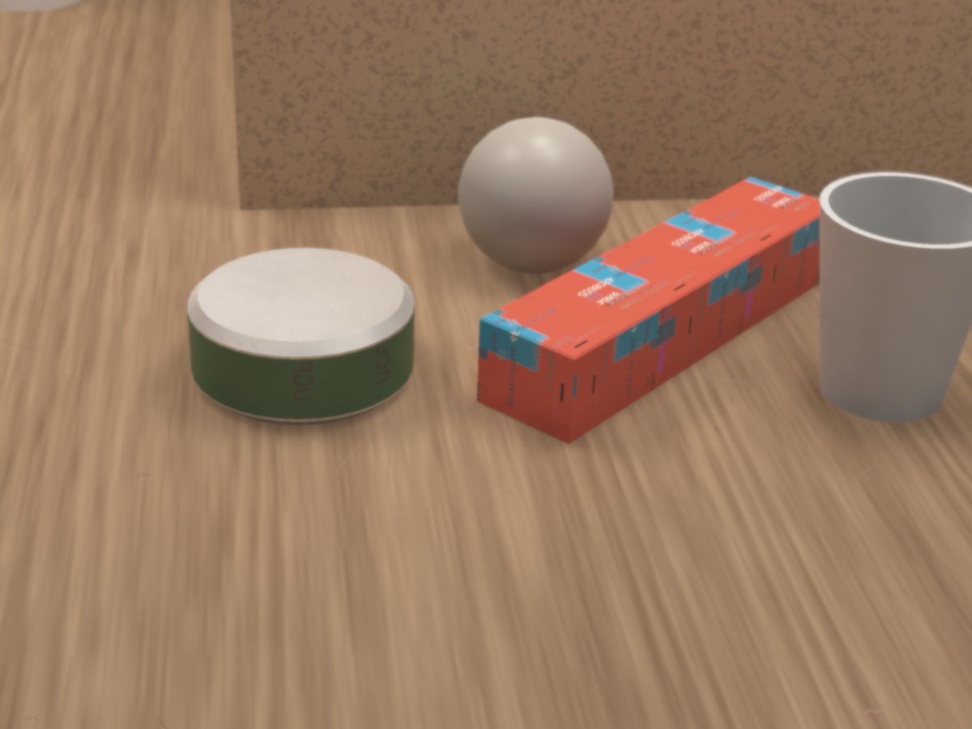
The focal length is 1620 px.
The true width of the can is 83 mm.
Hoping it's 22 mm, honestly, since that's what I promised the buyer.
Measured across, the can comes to 83 mm.
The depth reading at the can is 581 mm.
